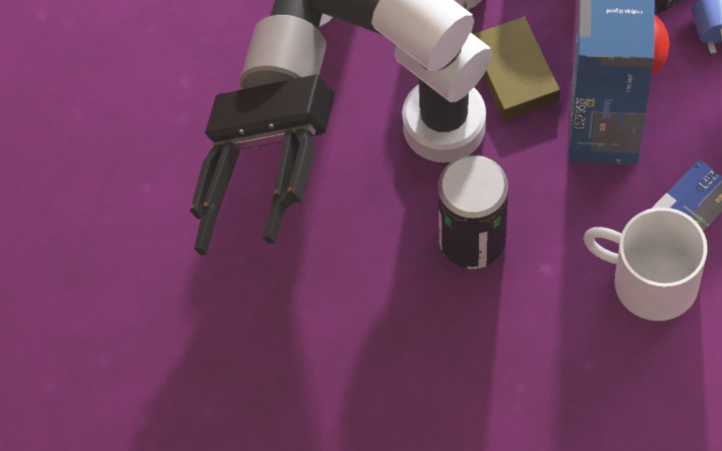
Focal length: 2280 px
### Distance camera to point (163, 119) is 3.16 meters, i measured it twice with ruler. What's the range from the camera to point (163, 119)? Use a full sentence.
Seen from the camera, point (163, 119) lies at a depth of 3.16 meters.

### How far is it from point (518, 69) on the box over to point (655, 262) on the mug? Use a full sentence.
The straight-line distance between point (518, 69) on the box and point (655, 262) on the mug is 0.33 meters.

